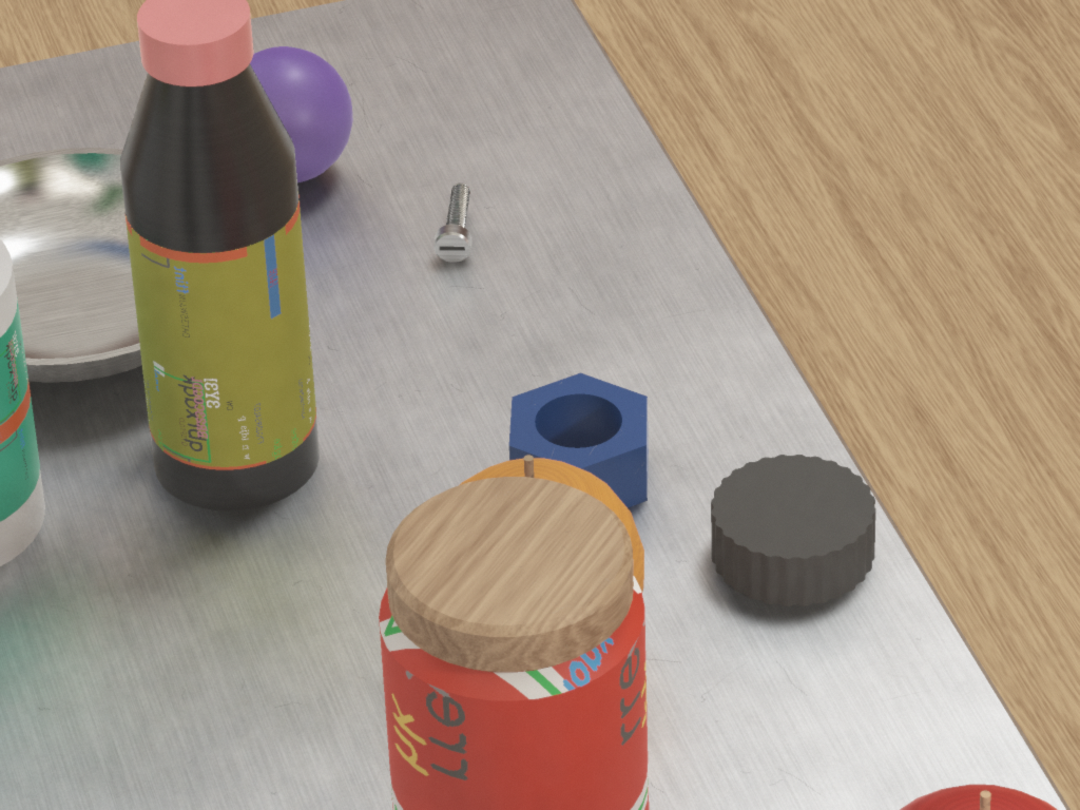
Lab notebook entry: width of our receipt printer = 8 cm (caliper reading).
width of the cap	4 cm.
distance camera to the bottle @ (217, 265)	113 cm.
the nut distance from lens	119 cm.
